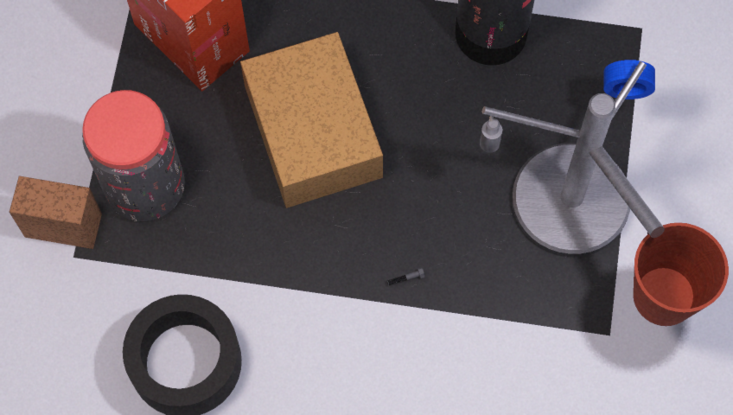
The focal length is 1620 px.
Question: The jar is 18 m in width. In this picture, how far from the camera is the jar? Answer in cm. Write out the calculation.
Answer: 18 m can't be right, so I'll go by the picture.
Physical size ~ 8.0 cm
Edges: (94, 172), (172, 139)
Size in pixels = sqrt((172 - 94)**2 + (172 - 139)**2) = 85 px
Distance = focal length * physical size / size in pixels = 1620 * 8.0 / 85 = 152.5 cm
